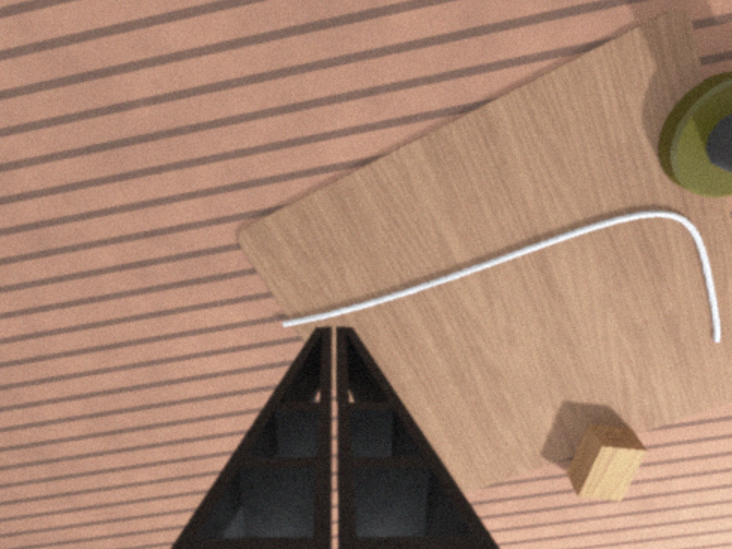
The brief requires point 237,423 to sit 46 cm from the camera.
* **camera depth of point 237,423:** 52 cm
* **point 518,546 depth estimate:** 62 cm
